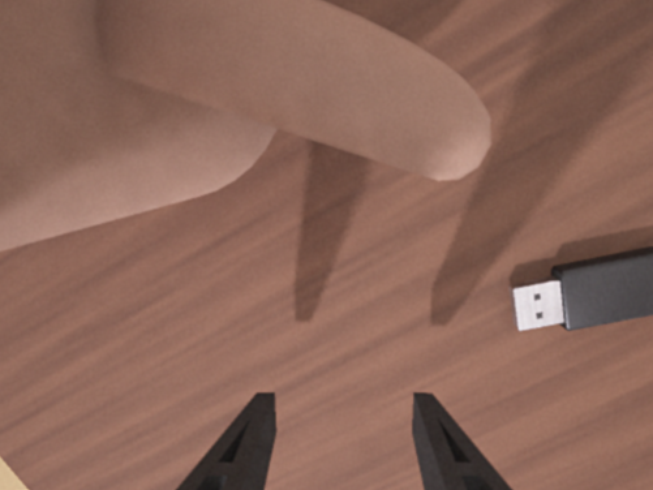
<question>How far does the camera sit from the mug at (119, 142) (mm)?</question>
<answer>44</answer>
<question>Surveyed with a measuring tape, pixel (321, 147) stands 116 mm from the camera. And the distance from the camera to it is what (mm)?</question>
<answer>116</answer>
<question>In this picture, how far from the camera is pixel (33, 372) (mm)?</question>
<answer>135</answer>
